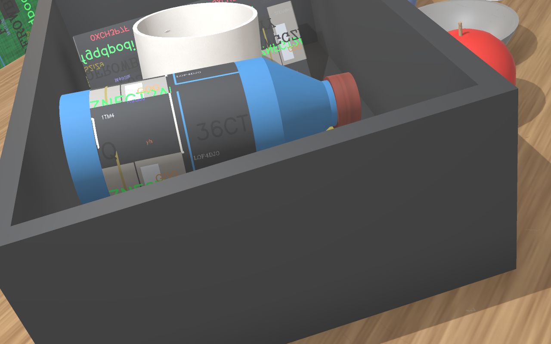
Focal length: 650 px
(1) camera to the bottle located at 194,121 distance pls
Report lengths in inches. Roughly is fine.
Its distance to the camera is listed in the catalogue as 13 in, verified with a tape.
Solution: 13 in
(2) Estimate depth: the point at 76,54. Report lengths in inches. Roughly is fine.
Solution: 25 in
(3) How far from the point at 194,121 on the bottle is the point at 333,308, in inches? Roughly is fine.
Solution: 5 in
